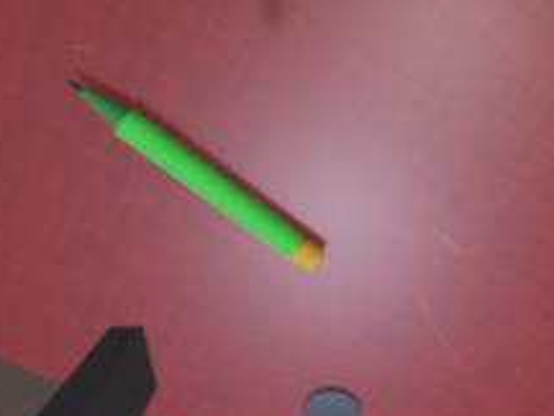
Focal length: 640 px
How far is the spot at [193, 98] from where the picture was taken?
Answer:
21.9 centimetres
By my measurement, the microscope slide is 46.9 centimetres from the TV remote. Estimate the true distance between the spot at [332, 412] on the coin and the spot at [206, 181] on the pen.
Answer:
10.8 centimetres
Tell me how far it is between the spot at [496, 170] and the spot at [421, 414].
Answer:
10.7 centimetres
